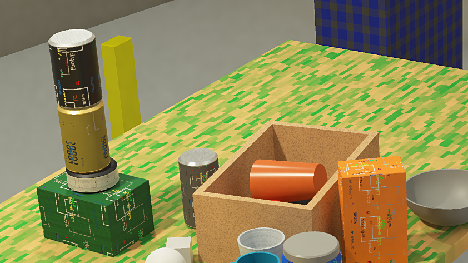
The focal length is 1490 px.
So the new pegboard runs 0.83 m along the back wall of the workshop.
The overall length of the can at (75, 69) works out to 0.13 m.
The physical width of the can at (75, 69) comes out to 0.07 m.
